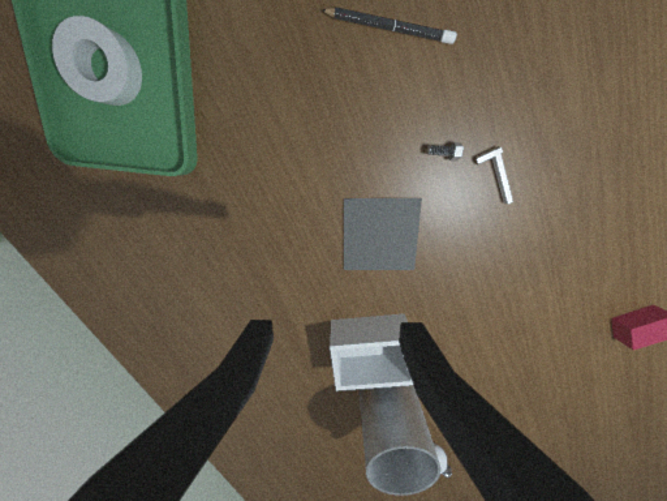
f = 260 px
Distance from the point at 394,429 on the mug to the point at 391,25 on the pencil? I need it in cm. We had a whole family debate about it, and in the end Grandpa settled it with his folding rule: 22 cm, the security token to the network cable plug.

39.9

